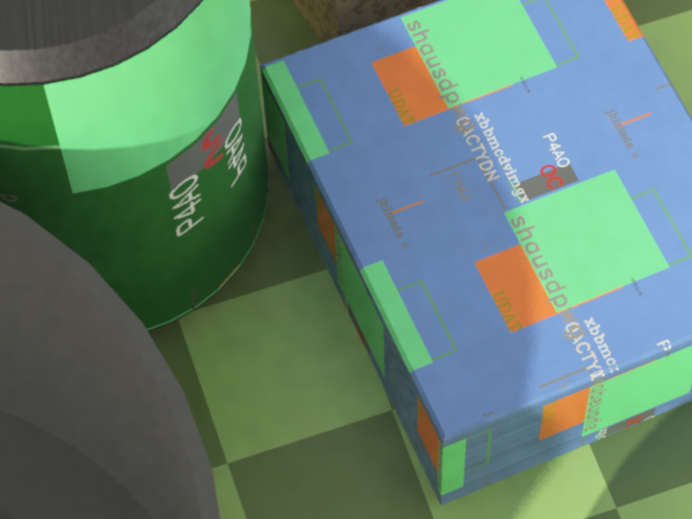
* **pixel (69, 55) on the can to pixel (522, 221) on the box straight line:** 11 centimetres
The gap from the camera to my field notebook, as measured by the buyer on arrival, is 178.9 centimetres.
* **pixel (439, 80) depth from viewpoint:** 46.3 centimetres
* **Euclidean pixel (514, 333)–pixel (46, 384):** 9.3 centimetres
